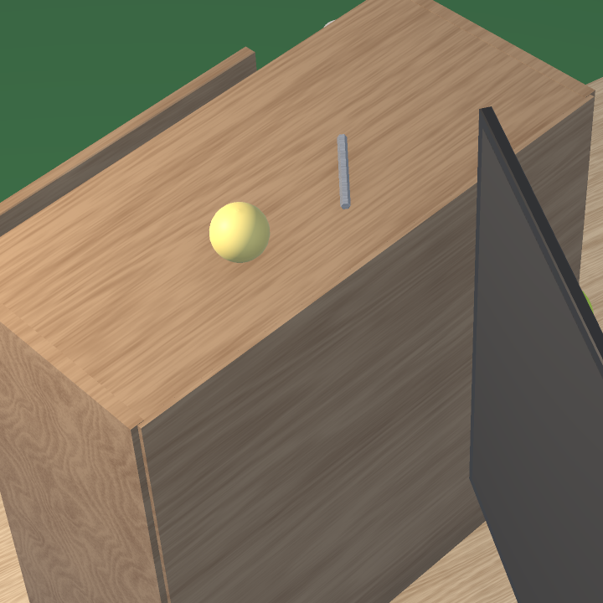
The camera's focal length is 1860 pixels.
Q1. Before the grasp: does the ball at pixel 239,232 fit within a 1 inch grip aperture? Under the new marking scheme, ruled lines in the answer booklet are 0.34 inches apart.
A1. No.

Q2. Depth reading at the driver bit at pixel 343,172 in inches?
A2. Approx. 49.9 inches.

